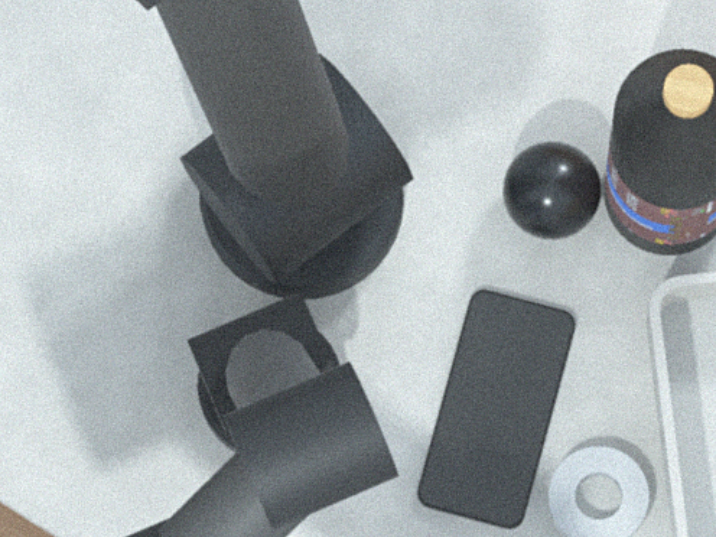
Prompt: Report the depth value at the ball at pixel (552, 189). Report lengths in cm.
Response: ~300 centimetres.

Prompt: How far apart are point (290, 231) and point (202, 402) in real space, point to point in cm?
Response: ~16 centimetres.

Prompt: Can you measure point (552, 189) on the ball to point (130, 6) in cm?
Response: ~33 centimetres.

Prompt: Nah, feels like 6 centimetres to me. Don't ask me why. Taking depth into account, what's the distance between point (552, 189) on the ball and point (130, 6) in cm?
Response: ~33 centimetres.

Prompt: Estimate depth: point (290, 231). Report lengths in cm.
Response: ~292 centimetres.

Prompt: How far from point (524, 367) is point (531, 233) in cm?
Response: ~9 centimetres.

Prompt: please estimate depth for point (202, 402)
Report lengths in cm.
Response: ~301 centimetres.

